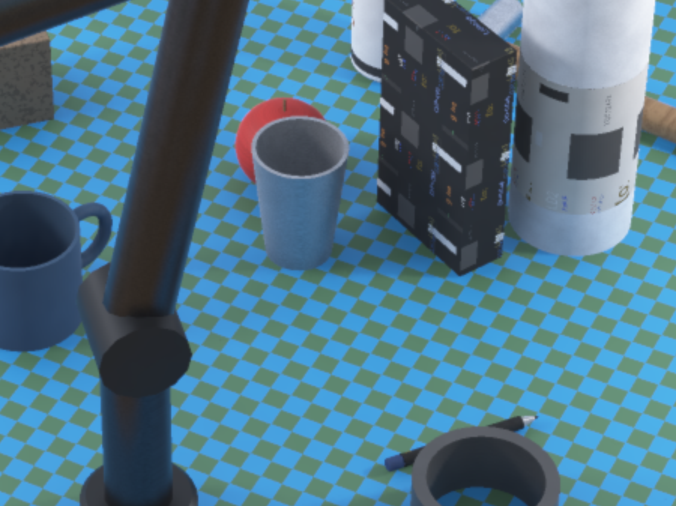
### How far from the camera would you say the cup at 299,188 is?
roughly 6.8 feet

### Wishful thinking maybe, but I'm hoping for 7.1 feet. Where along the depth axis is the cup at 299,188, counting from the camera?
roughly 6.8 feet

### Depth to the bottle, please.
roughly 6.6 feet

